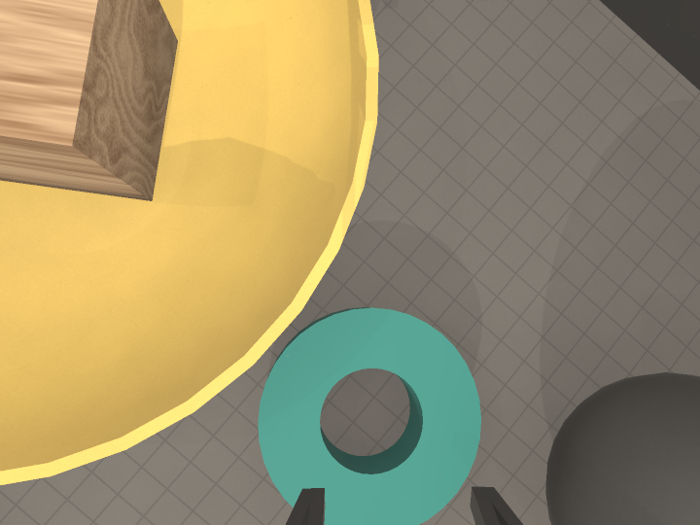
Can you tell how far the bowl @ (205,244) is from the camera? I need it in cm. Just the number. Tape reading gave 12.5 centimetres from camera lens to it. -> 12.5
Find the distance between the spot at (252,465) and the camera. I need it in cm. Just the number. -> 13
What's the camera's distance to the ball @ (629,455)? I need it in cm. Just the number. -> 9.8
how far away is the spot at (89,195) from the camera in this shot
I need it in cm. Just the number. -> 12.8
